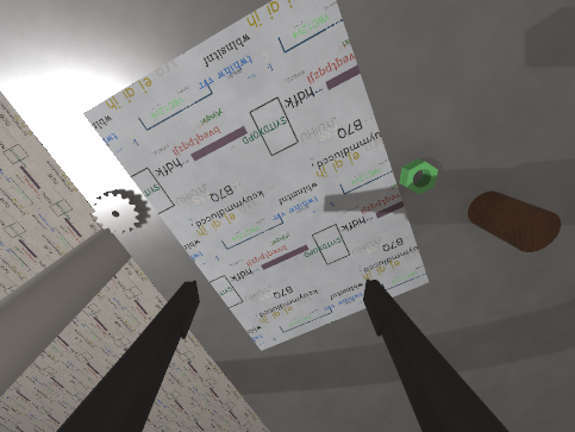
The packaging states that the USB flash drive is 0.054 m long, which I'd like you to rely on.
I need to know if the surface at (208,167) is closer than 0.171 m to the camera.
No.
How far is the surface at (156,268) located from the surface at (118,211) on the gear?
0.069 m.
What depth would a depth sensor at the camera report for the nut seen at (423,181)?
0.237 m.
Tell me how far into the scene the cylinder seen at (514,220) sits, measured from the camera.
0.21 m.
